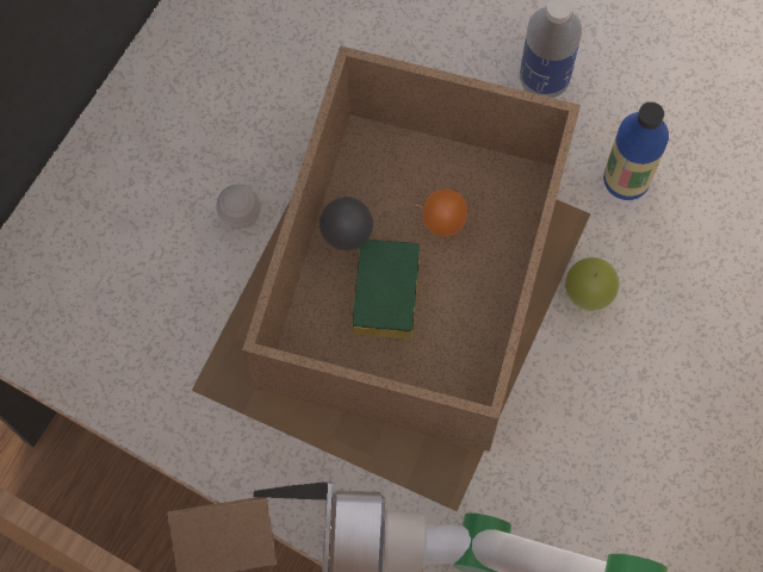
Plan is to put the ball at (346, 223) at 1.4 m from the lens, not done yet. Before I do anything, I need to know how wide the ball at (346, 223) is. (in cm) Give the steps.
Distance from the camera ≈ 184.2 cm
Endpoints: (320, 223), (372, 223)
Span in the image = 372 − 320 = 52 px
Focal length ≈ 1500 px
True span = distance from the camera × span in the image / focal length = 184.2 × 52 / 1500 = 6.4 cm
